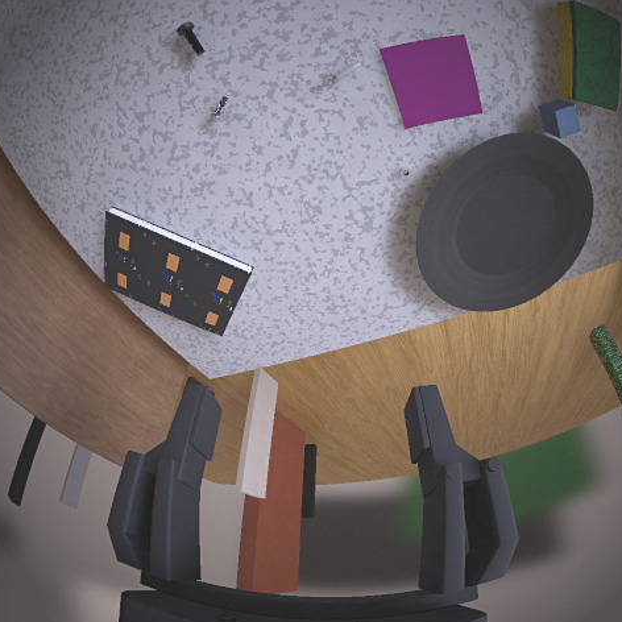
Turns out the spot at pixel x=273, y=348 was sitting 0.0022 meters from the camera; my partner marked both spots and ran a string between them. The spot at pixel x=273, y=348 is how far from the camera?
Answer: I think there's been a mix-up: it looks like 0.453 meters, not 0.0022 meters.
